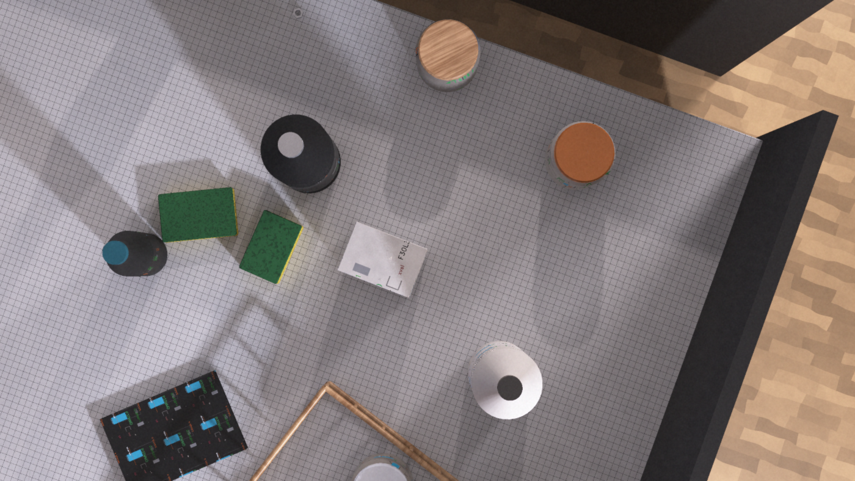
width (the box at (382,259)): 0.07 m
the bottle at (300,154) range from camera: 2 m
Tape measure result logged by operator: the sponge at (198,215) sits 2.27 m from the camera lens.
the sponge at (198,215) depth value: 2.27 m
